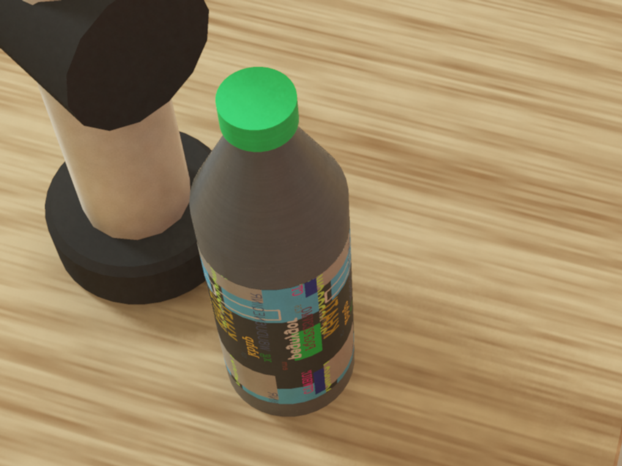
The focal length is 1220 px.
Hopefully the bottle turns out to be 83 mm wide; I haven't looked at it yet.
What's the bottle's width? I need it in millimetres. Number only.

64

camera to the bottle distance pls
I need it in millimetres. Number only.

480

